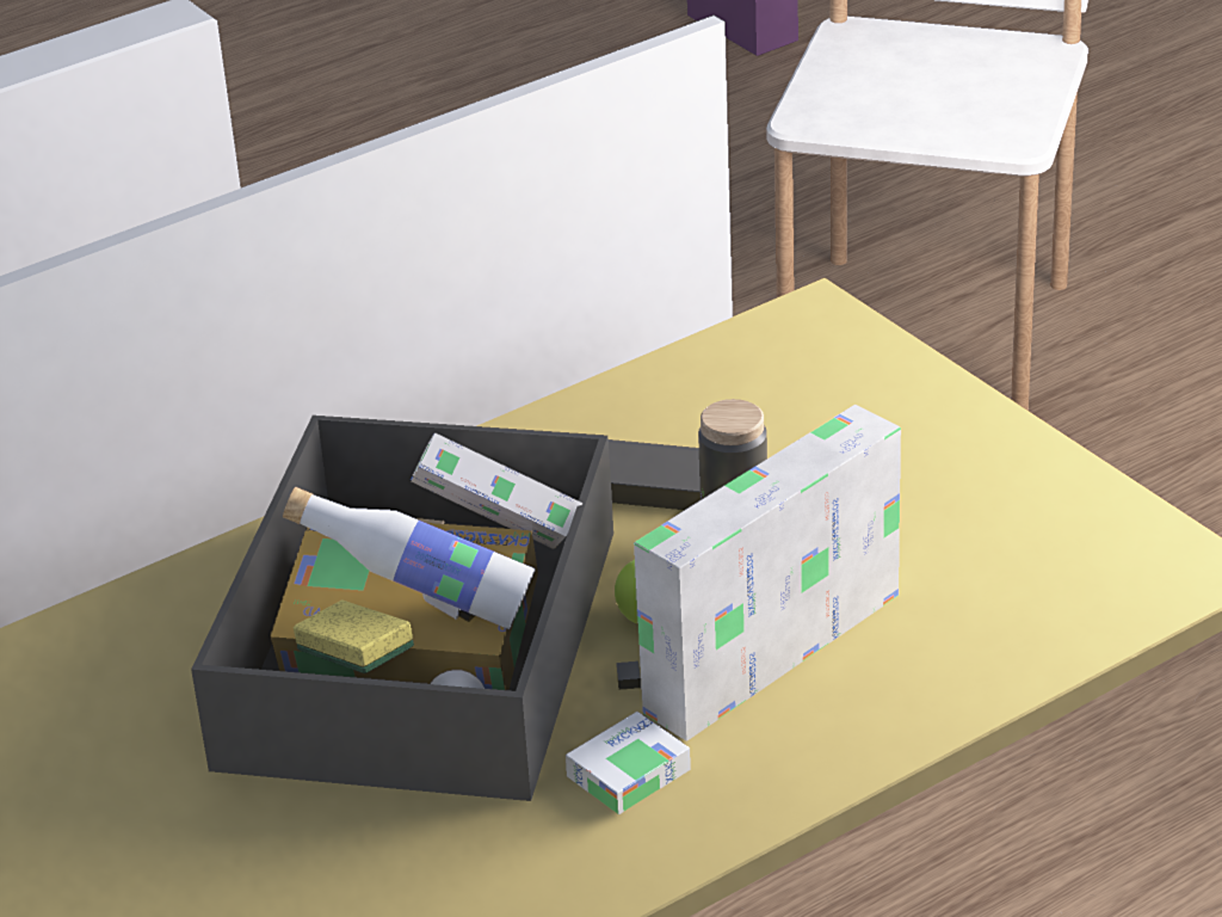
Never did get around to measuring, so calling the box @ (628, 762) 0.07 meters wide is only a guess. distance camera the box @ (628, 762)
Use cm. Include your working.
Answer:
True size ≈ 9.1 cm
Opposite edges: (585, 789), (670, 735)
Size in the image = √((670 - 585)² + (789 - 735)²) = 101 px
Focal length ≈ 2850 px
Depth = focal length · true size / size in the image = 2850 · 9.1 / 101 = 256.8 cm
